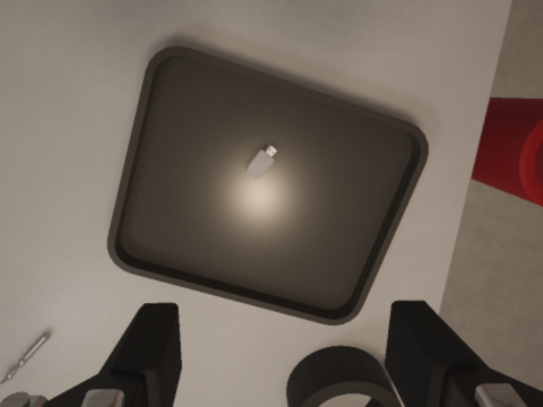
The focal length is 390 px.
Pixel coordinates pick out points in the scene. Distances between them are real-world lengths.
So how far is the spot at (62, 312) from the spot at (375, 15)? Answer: 36.7 cm
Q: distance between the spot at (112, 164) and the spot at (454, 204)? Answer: 29.4 cm
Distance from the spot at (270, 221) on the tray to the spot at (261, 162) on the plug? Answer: 5.4 cm
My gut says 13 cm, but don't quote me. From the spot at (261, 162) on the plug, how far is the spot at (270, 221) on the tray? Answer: 5.4 cm
